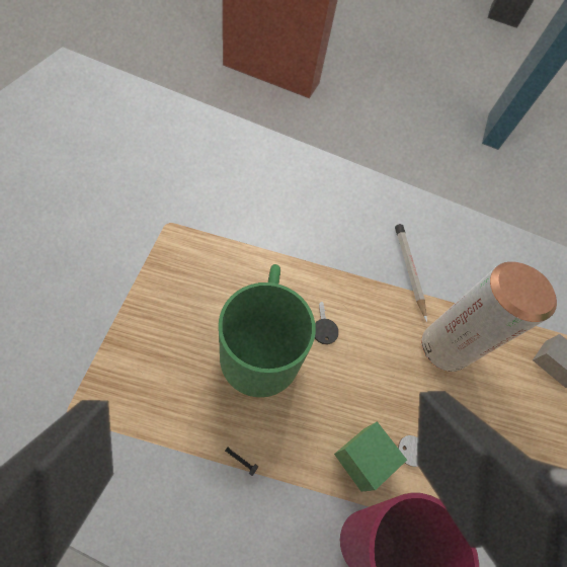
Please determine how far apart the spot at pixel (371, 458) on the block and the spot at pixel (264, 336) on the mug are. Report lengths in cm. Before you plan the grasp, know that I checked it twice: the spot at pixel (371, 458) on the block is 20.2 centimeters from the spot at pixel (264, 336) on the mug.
20.2
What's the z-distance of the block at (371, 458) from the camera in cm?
43.8
